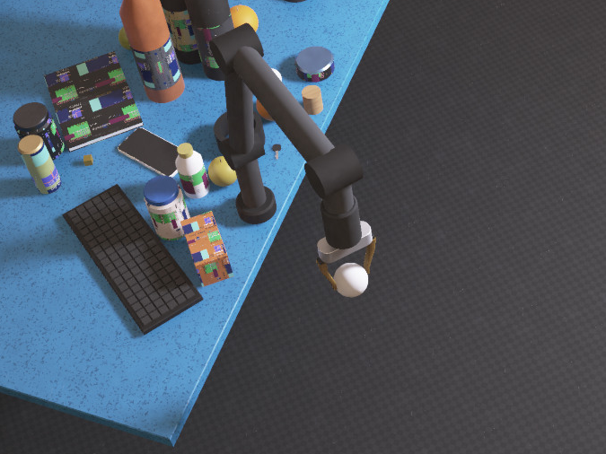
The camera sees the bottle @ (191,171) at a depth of 7 ft.
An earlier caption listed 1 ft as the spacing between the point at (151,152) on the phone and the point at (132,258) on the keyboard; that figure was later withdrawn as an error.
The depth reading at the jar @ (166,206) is 6.8 ft.
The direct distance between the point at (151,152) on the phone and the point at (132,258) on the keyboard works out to 0.9 ft.
